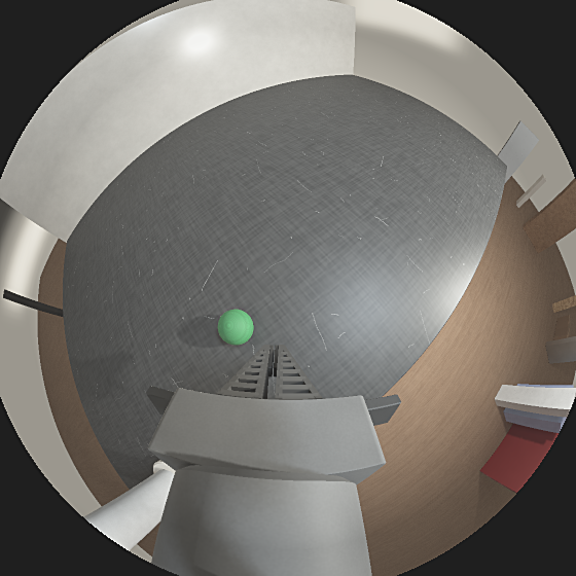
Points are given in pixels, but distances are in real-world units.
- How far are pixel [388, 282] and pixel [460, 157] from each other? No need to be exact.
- My estimate is 54 centimetres.
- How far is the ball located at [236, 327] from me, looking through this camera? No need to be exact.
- About 20 centimetres.
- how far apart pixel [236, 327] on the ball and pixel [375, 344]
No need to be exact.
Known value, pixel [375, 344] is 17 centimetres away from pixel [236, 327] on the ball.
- 17 centimetres
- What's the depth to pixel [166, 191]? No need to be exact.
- That's 34 centimetres.
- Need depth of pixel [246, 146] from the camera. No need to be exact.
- That's 35 centimetres.
